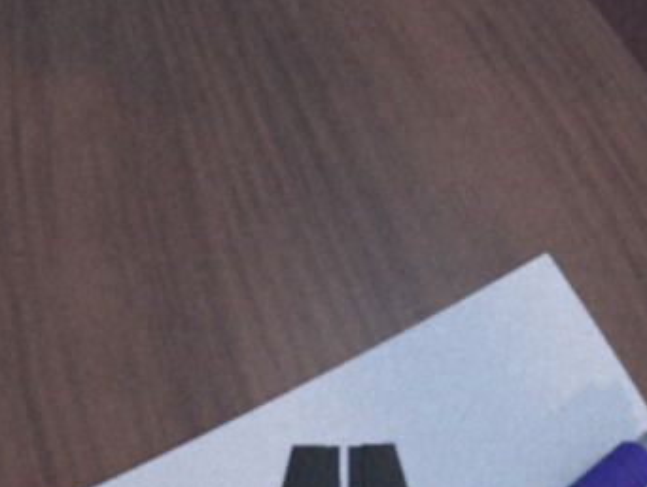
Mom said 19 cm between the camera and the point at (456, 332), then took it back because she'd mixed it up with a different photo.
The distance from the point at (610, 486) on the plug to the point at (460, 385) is 6.5 cm.
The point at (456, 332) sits 21.8 cm from the camera.
